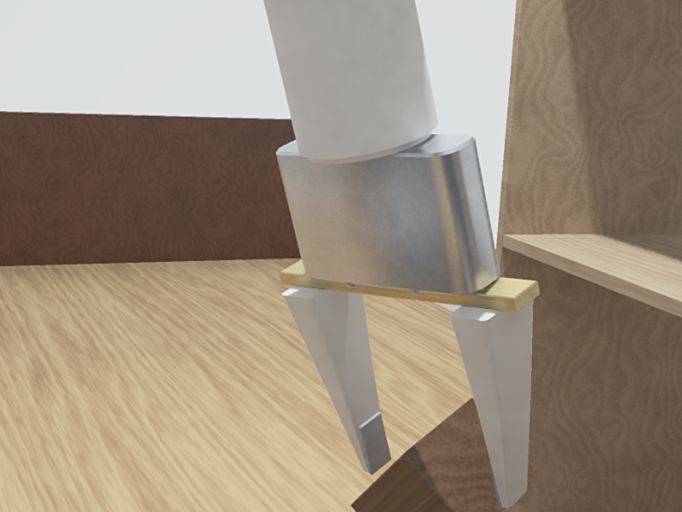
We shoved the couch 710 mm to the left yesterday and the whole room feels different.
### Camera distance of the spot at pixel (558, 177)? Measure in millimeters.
Roughly 671 mm.

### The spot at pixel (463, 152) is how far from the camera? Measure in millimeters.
It's 413 mm away.

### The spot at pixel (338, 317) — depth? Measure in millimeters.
Depth: 491 mm.

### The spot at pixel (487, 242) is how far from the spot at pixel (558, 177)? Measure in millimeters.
About 258 mm apart.

